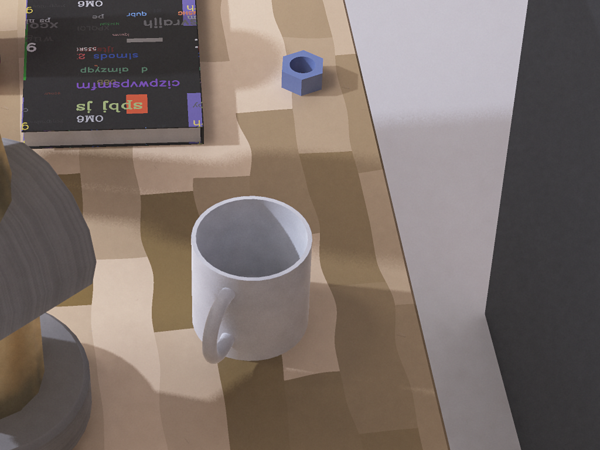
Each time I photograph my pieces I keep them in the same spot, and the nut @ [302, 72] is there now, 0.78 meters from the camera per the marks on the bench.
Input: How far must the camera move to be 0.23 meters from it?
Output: 0.55 meters.
